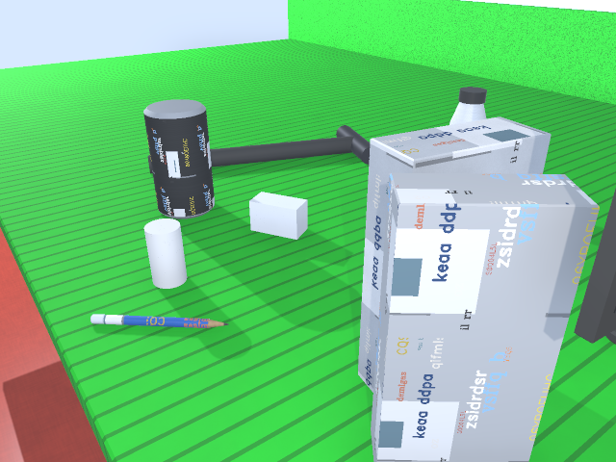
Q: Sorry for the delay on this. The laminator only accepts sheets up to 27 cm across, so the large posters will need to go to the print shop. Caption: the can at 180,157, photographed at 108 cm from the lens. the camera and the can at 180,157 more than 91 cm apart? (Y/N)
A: Y.
